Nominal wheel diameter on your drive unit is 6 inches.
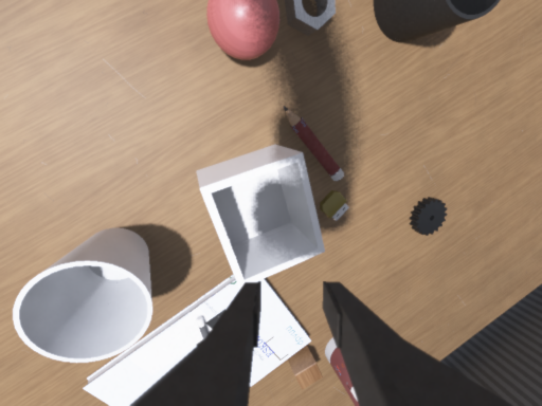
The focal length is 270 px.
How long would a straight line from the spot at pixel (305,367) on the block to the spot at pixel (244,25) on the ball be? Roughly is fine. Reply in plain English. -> The direct distance between the spot at pixel (305,367) on the block and the spot at pixel (244,25) on the ball works out to 15 inches.
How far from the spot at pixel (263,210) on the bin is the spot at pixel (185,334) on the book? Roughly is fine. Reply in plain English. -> The distance from the spot at pixel (185,334) on the book to the spot at pixel (263,210) on the bin is 6 inches.
